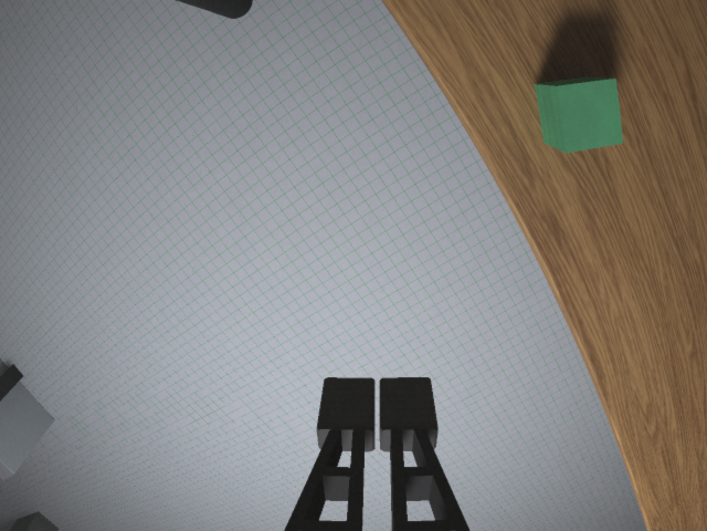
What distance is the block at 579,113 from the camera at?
Roughly 0.247m
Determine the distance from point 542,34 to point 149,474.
Roughly 1.996m
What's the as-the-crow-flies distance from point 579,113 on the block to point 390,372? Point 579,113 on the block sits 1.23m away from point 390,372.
1.23m
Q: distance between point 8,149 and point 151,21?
Roughly 0.681m
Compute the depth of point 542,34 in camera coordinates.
Roughly 0.279m
